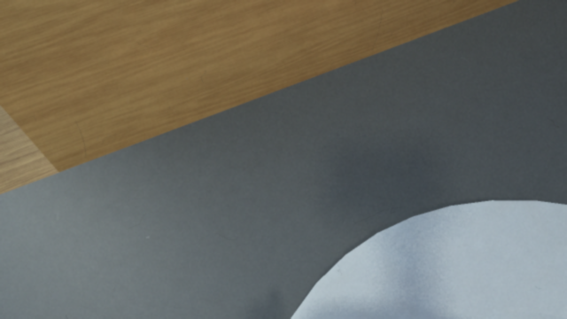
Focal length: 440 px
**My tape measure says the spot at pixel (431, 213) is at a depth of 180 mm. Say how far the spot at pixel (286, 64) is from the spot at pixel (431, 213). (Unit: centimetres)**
26.9 cm

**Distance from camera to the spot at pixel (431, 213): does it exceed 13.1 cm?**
yes

